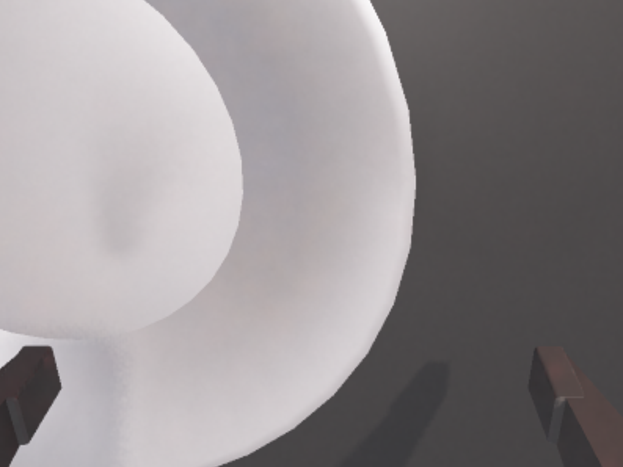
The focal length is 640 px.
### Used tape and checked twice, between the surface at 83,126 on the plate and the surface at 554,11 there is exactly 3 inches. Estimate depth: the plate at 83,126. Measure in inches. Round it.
~4 inches

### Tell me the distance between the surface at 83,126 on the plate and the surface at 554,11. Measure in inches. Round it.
3 inches

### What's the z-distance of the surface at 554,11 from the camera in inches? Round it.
~4 inches

